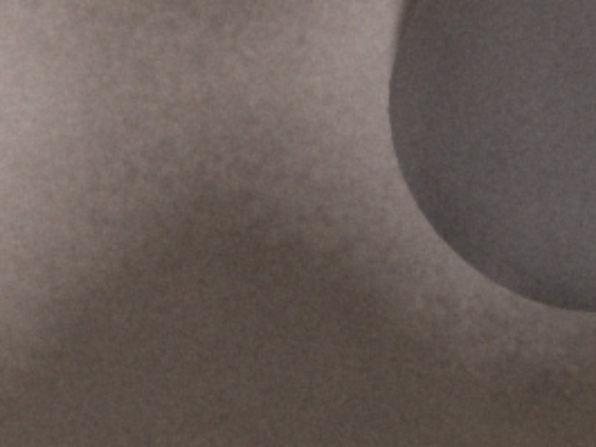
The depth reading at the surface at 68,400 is 15.9 cm.
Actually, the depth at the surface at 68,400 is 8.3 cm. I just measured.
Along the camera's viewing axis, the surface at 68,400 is 8.3 cm out.
